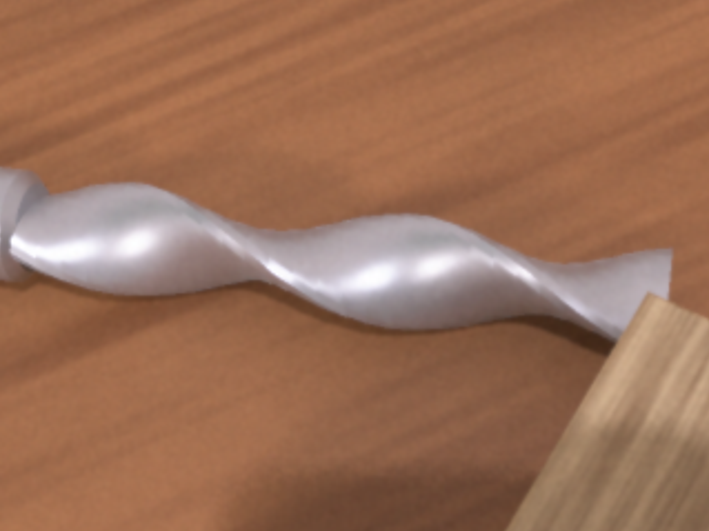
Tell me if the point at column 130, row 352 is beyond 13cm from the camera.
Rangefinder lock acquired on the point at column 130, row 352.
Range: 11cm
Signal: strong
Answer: nope
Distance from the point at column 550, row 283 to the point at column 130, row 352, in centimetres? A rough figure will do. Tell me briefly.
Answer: Straight line: 4cm.
